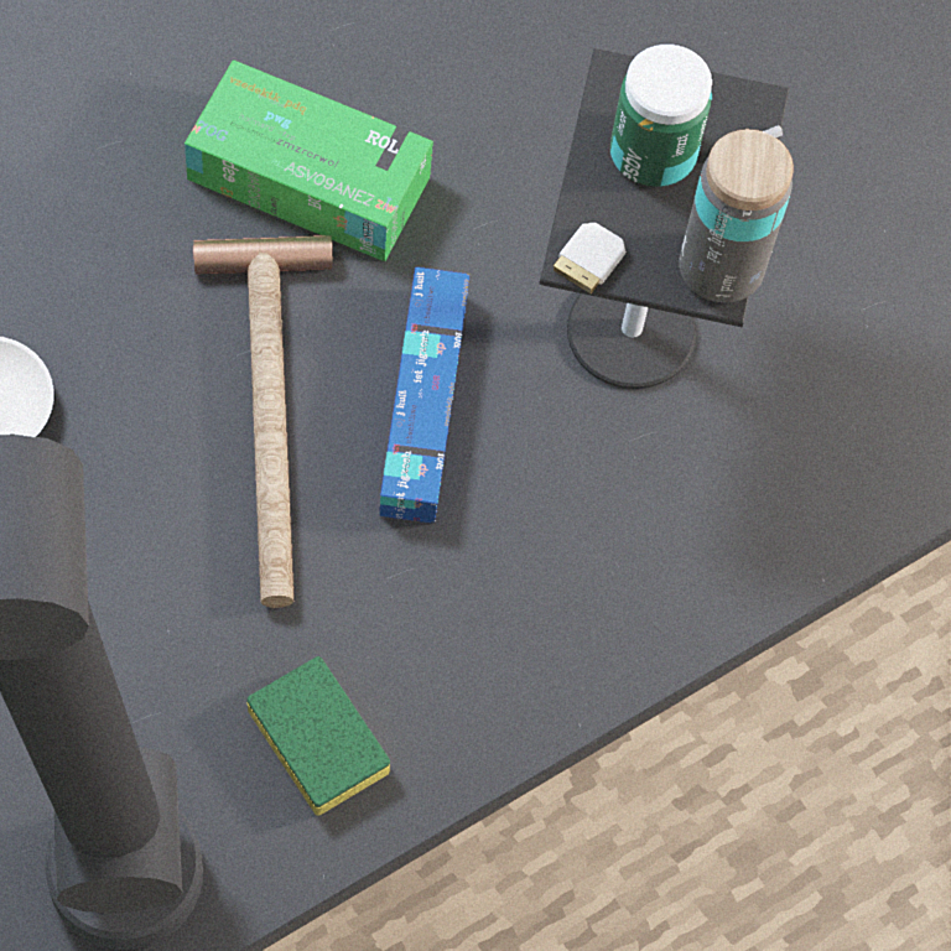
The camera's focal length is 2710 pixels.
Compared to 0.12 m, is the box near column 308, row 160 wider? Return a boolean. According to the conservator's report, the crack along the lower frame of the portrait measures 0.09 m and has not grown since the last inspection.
false
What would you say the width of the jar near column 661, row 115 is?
around 0.06 m
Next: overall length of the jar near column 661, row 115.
around 0.1 m
